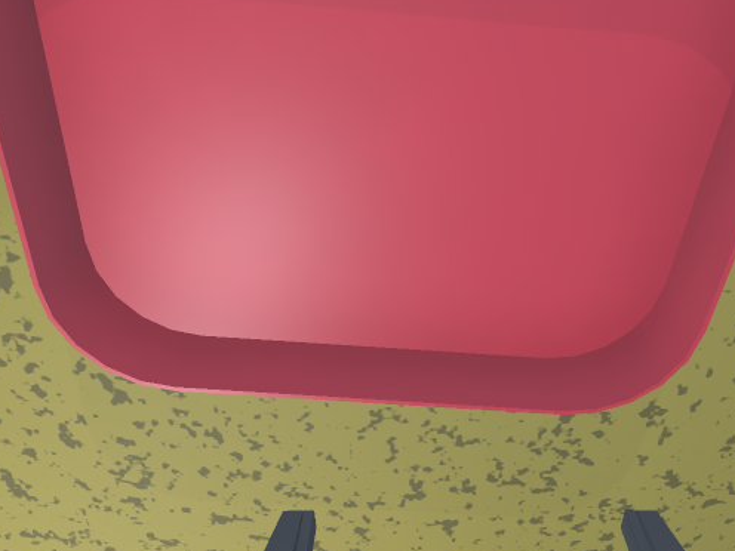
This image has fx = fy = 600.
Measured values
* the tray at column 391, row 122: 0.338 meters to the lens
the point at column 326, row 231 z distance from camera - 0.374 meters.
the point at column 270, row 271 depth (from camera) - 0.391 meters.
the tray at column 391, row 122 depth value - 0.338 meters.
